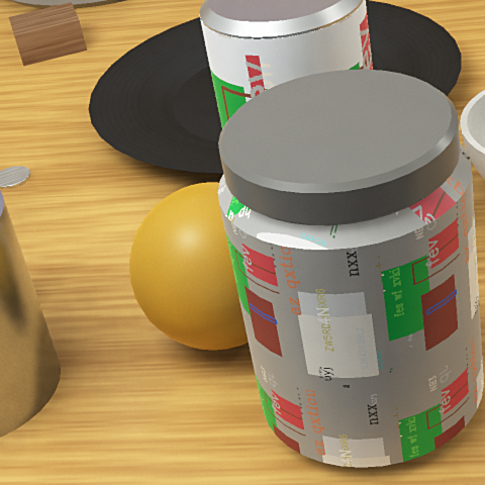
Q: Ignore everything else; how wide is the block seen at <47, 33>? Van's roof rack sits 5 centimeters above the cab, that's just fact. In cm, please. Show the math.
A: Distance: about 70.8 cm
Edge pixels: (17, 41), (79, 25)
Apparent size = sqrt((79 - 17)^2 + (41 - 25)^2) = 64 px
Focal length: about 1130 px
Real size = distance * apparent size / focal length = 70.8 * 64 / 1130 = 4.0 cm
